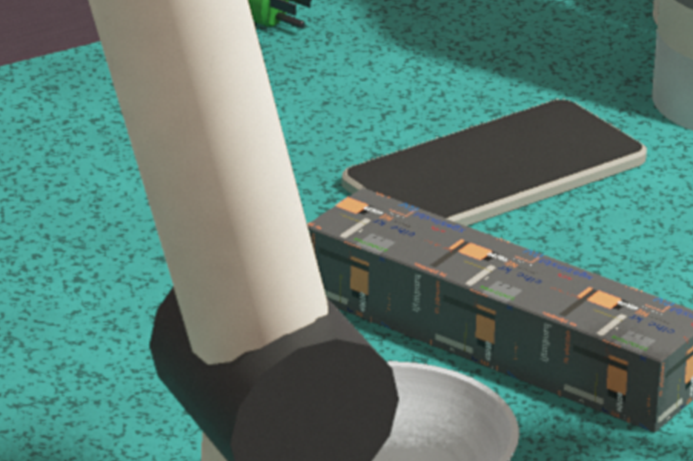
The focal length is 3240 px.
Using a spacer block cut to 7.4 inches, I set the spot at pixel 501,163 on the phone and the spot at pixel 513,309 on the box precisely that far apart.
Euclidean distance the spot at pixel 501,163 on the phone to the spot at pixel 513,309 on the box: 7.4 inches
